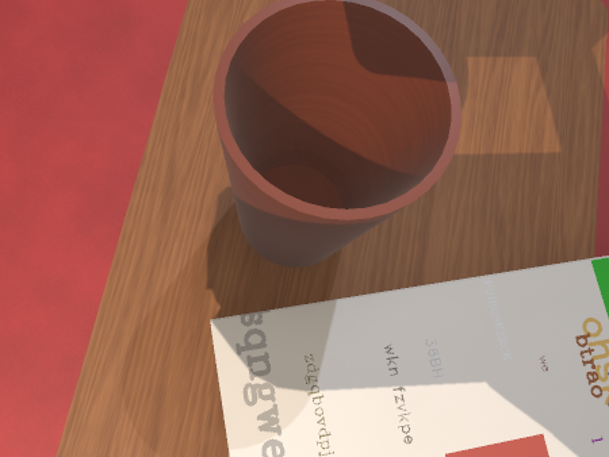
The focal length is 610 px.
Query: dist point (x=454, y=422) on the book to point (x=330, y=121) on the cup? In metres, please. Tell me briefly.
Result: Around 0.129 m.
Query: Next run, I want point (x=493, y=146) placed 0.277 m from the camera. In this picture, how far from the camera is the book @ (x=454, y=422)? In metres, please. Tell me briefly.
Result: About 0.242 m from the camera.
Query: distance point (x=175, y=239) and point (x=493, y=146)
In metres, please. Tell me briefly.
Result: Around 0.157 m, point to point.
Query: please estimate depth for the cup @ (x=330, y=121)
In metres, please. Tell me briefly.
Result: Estimated at 0.238 m.
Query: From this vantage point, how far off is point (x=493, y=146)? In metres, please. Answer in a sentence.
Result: The camera is 0.295 m from point (x=493, y=146).
